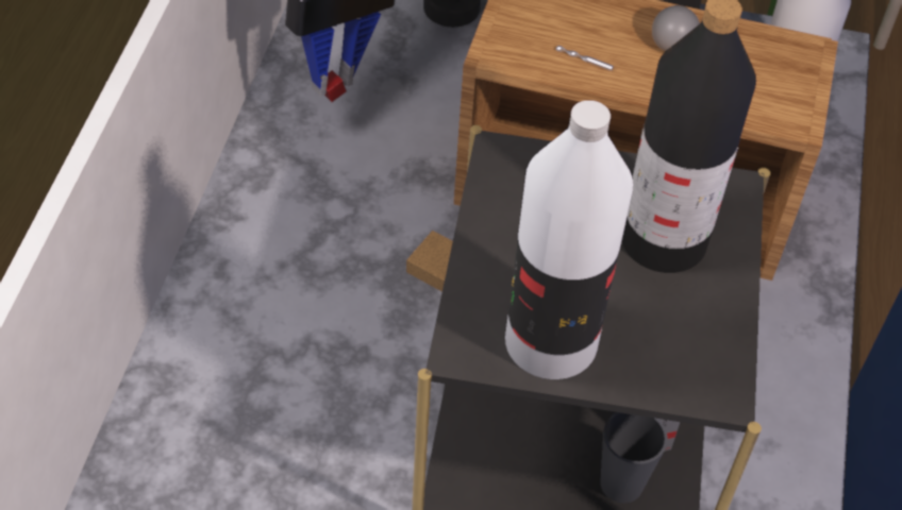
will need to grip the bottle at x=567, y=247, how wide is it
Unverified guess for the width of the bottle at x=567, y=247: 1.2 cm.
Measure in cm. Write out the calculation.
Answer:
Depth ≈ 119.9 cm
Opposite edges: (519, 232), (619, 246)
Span in the image = √((619 - 519)² + (246 - 232)²) = 101 px
Focal length ≈ 1420 px
Physical span = depth · span in the image / focal length = 119.9 · 101 / 1420 = 8.5 cm
